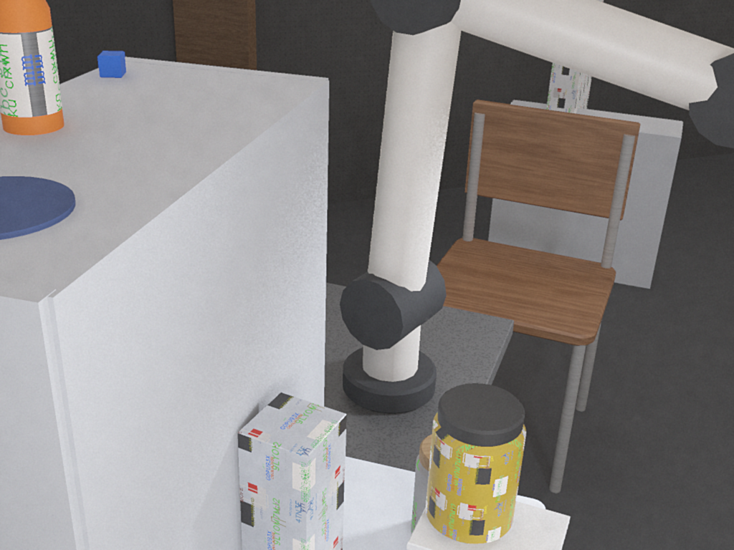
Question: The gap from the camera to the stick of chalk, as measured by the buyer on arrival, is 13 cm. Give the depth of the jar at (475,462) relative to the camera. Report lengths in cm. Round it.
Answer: I'd estimate 66 cm.

